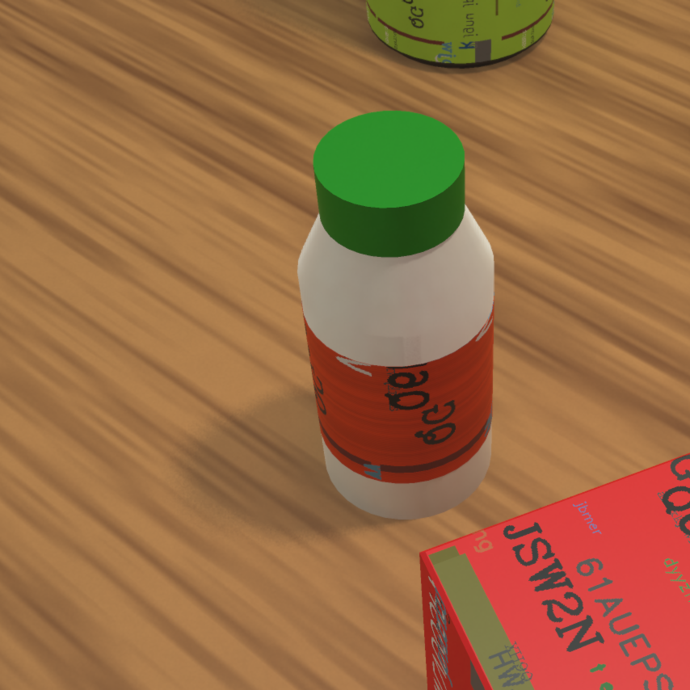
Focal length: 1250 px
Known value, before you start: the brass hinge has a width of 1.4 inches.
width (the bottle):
1.6 inches.
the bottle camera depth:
9.9 inches.
